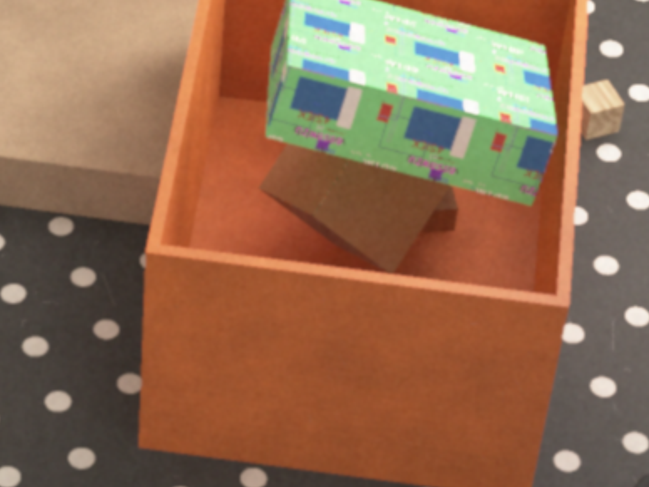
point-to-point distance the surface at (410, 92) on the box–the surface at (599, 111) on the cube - 0.39 metres.
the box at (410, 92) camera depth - 1.98 metres.
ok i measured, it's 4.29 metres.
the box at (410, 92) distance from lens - 4.29 metres.
